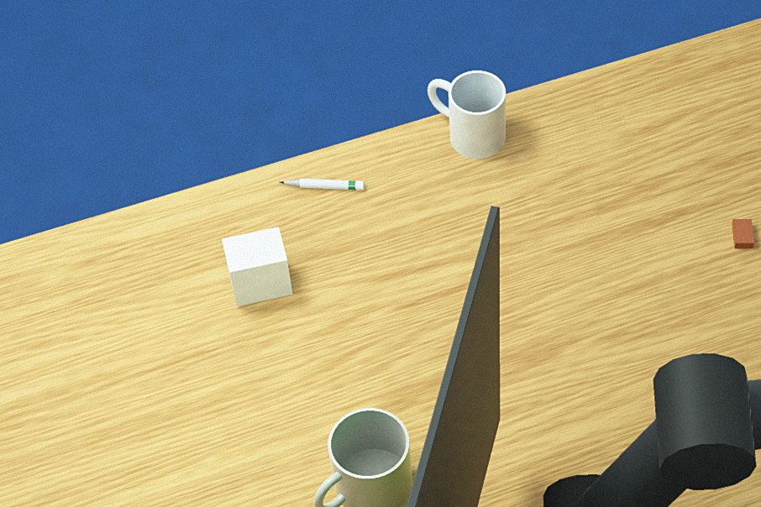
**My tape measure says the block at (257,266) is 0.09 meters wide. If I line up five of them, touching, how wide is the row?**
0.45 meters

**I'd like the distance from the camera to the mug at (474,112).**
Around 3.14 meters

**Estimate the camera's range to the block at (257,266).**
Around 2.99 meters

